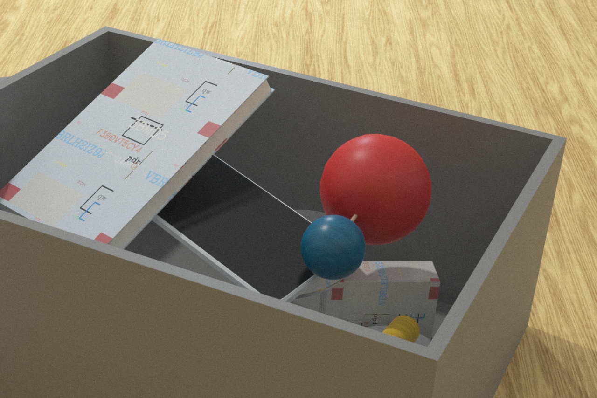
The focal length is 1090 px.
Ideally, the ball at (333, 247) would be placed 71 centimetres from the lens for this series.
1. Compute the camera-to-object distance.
69.4 centimetres
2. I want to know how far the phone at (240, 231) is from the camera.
75.1 centimetres
